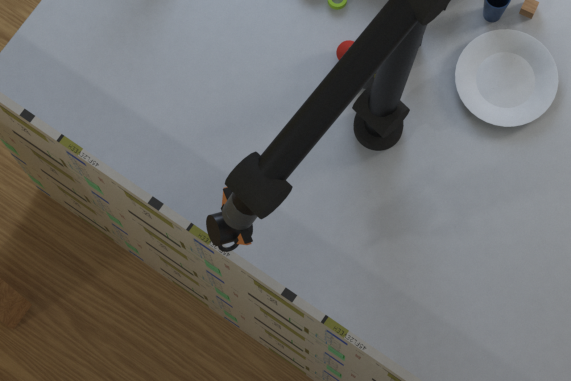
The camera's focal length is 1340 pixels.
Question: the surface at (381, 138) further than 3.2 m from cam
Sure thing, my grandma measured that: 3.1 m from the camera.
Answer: No

